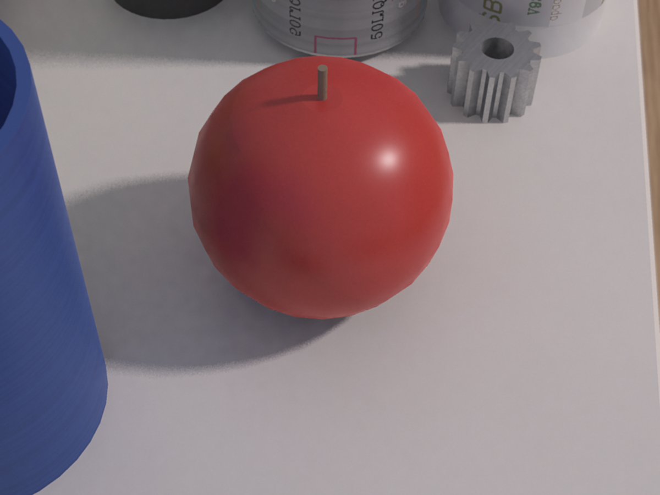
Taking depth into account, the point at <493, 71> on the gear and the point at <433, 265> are 7.3 cm apart.
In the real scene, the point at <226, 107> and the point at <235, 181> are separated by 2.5 cm, point to point.
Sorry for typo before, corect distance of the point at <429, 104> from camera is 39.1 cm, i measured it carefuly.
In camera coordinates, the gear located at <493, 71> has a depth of 37.1 cm.
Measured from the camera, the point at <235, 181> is 28.8 cm away.
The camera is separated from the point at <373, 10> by 38.6 cm.
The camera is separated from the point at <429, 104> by 39.1 cm.
